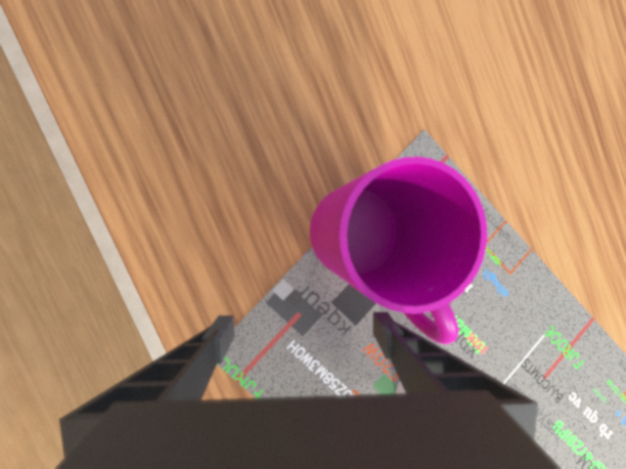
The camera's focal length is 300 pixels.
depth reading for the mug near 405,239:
7.9 inches
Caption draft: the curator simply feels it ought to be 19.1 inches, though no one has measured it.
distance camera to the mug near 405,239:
7.9 inches
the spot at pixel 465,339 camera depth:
9.1 inches
